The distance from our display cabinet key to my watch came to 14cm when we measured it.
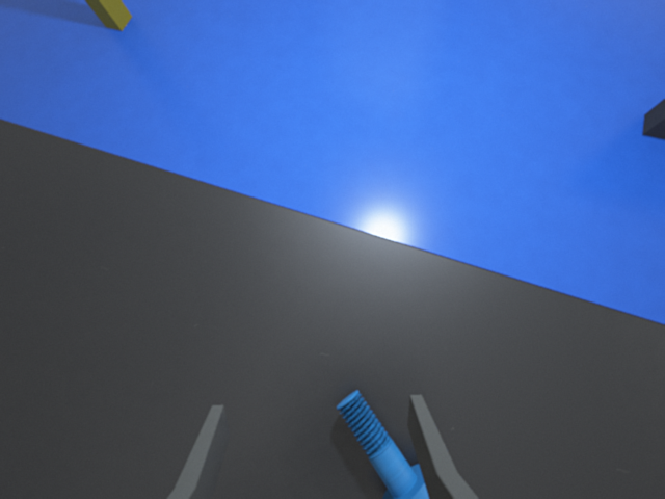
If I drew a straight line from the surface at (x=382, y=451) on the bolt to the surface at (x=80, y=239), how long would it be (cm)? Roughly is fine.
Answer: 32
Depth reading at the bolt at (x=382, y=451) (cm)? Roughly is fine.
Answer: 20
